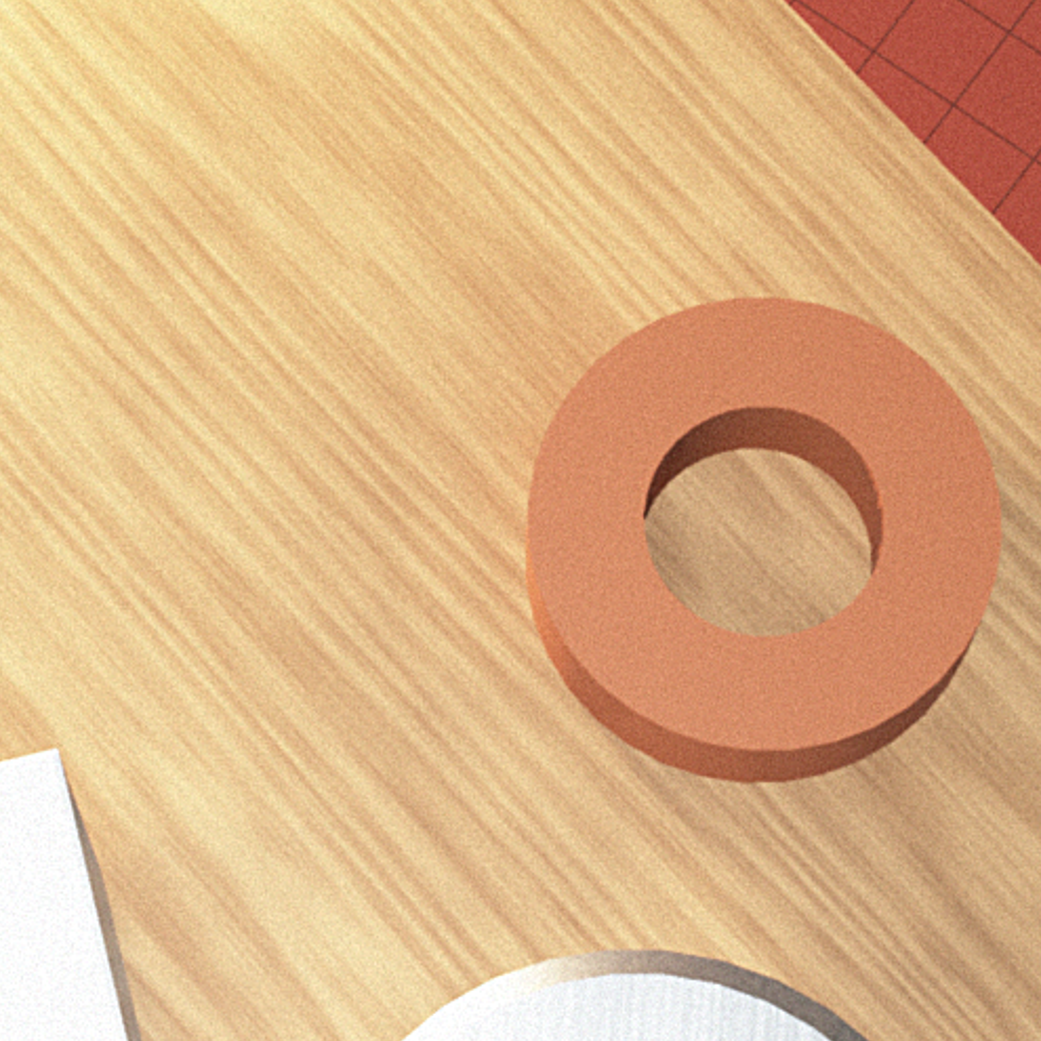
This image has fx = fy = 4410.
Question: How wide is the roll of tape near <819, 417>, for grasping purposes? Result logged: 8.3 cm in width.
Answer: 8.3 cm

